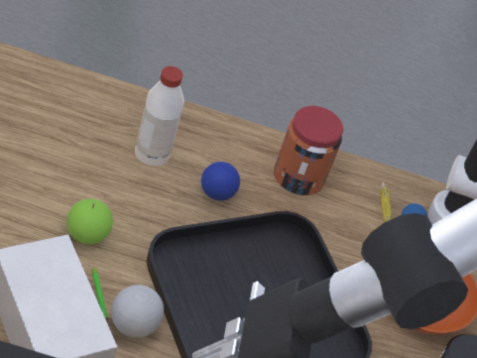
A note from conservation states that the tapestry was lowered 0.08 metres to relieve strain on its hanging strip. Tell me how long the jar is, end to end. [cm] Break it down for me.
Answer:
Depth ≈ 181.3 cm
Opposite edges: (292, 191), (325, 108)
Apparent span = √((325 − 292)² + (191 − 108)²) = 89 px
Focal length ≈ 1240 px
Actual span = depth × apparent span / focal length = 181.3 × 89 / 1240 = 13.0 cm
